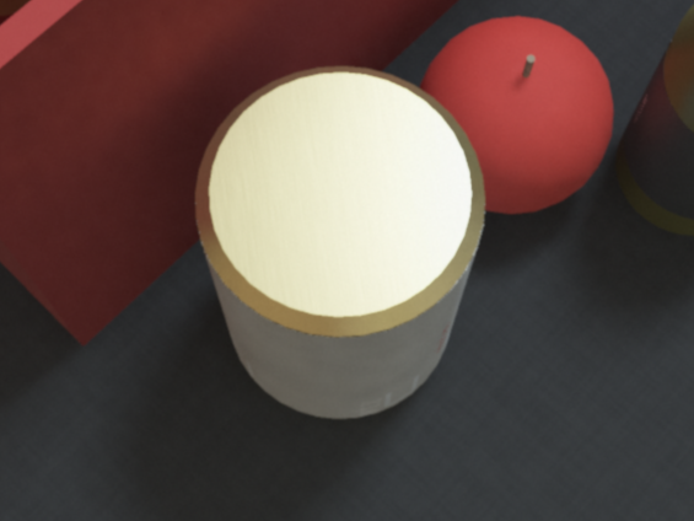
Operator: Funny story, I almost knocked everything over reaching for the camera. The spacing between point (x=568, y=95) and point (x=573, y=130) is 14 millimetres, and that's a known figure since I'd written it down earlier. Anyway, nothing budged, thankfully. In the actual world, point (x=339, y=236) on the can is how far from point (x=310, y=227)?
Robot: 10 millimetres
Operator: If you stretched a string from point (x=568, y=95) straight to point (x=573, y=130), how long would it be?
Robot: 14 millimetres
